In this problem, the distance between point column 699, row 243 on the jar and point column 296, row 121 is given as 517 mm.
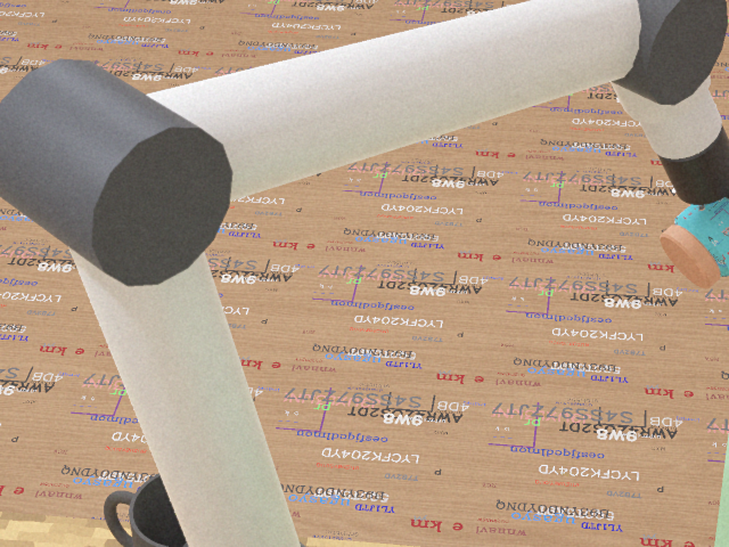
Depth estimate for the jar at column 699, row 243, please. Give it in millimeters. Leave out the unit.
1384
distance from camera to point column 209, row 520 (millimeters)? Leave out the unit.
1076
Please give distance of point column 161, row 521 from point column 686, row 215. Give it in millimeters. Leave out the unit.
486
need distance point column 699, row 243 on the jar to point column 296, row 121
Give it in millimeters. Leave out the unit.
517
